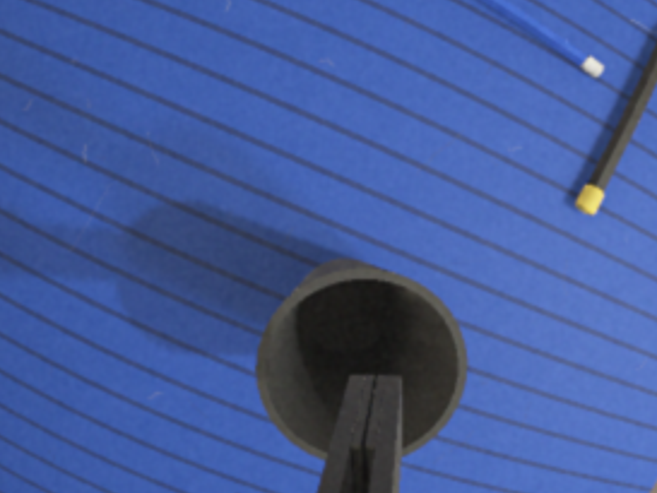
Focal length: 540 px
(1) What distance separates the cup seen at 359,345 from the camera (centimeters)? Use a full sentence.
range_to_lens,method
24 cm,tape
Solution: The cup seen at 359,345 has a depth from the camera of 24 cm.
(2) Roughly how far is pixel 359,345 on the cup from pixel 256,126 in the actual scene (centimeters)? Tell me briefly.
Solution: Straight-line distance, pixel 359,345 on the cup to pixel 256,126: 10.8 cm.
